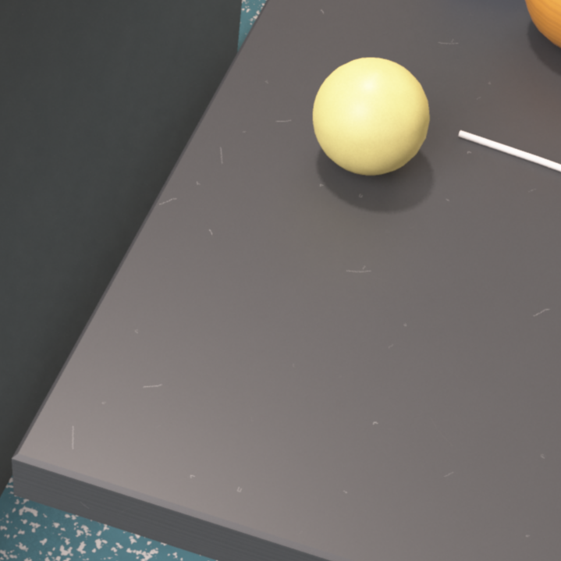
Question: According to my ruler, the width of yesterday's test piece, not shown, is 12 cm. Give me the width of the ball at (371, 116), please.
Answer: 5.5 cm.

